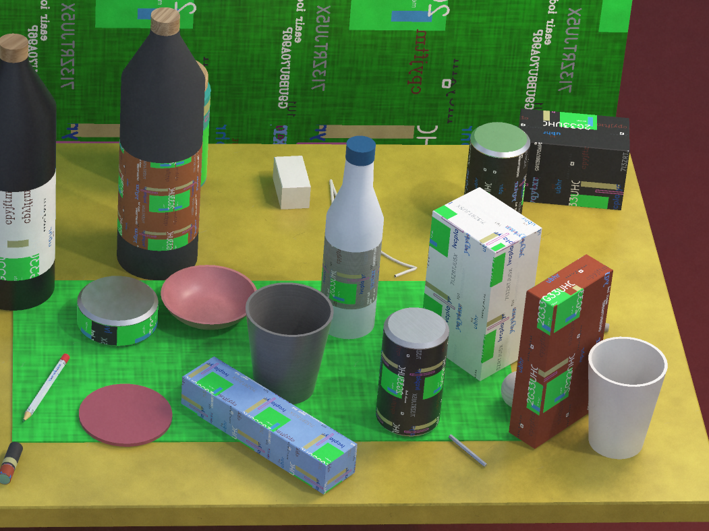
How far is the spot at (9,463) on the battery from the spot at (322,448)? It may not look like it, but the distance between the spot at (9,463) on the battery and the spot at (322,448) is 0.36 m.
0.36 m
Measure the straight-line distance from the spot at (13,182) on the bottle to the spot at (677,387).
About 0.84 m
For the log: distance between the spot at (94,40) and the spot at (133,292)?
About 0.53 m
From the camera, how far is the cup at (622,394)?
About 3.56 m
